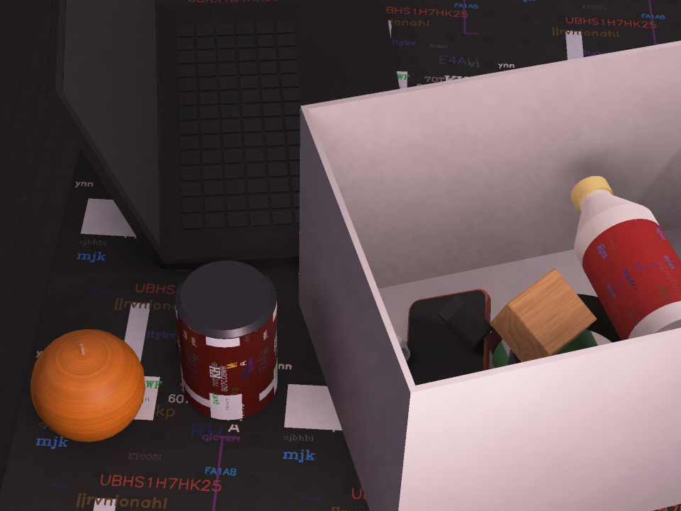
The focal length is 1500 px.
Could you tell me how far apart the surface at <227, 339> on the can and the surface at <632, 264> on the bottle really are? About 29.2 cm, straight-line.
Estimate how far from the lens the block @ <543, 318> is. About 103 cm from the camera.
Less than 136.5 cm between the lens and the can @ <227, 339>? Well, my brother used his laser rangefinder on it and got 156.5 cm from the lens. no
